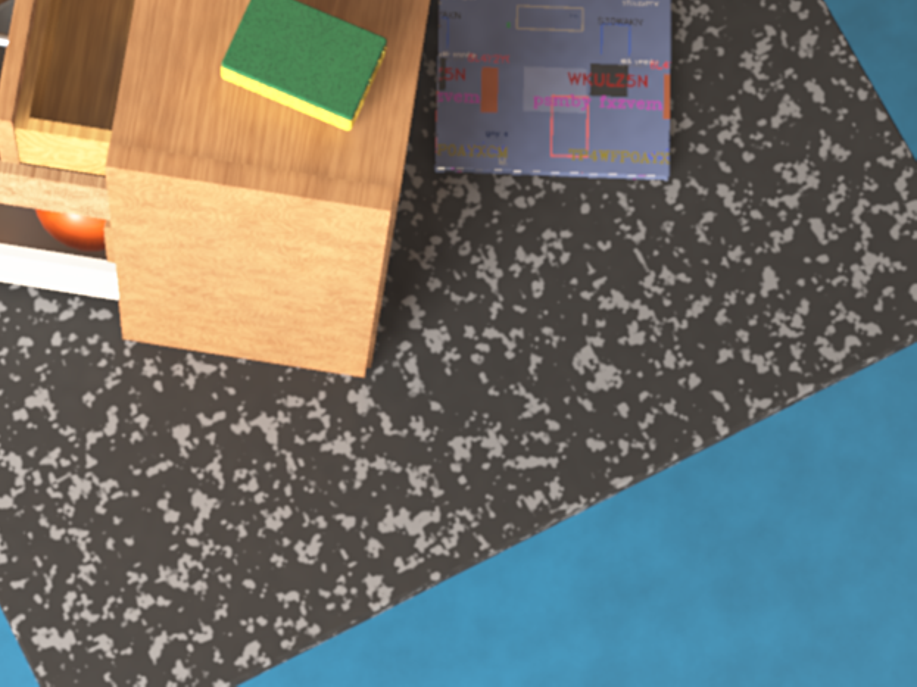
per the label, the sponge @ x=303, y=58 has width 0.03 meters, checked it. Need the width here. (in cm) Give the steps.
Actual span ≈ 3.0 cm (given)
No estimate is needed, so the answer is 3.0 cm.
